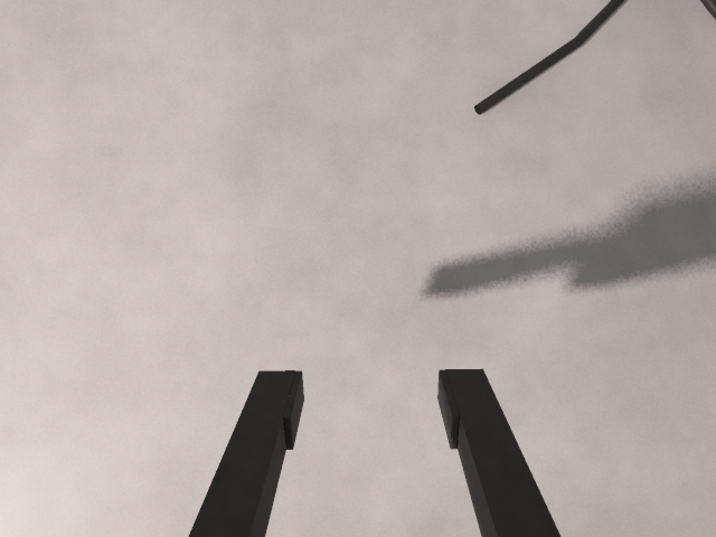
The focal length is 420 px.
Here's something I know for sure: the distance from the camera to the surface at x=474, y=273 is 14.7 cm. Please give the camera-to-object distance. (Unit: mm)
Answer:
147 millimetres
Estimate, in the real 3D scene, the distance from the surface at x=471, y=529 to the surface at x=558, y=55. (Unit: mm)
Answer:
166 millimetres
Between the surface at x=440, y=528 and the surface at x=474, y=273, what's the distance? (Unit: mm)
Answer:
85 millimetres
